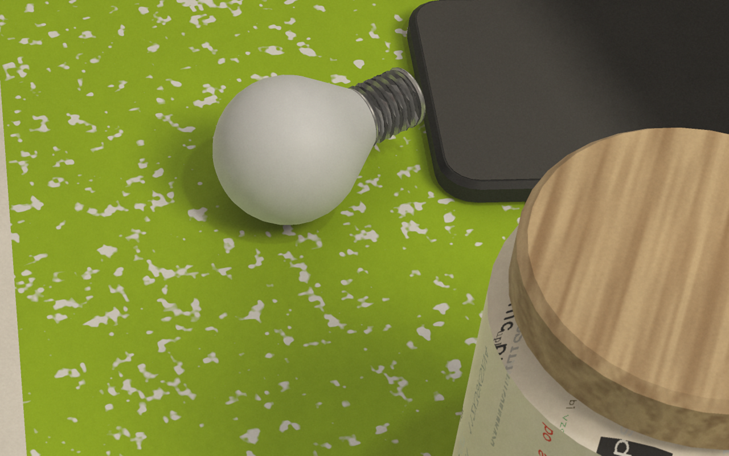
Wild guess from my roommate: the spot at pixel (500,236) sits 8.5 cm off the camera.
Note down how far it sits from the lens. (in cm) About 64.2 cm from the camera.
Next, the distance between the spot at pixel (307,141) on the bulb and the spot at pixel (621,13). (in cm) It's about 12.8 cm.
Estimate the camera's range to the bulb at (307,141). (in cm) 61 cm.
